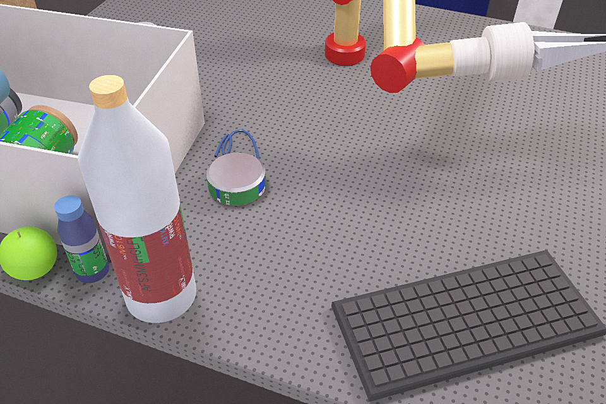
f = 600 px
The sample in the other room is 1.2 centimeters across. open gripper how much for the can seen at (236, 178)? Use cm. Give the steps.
Distance from the camera ≈ 86.0 cm
Edges: (207, 179), (265, 179)
Span in pixels = 265 − 207 = 58 px
True span = distance from the camera × span in pixels / focal length = 86.0 × 58 / 600 = 8.3 cm
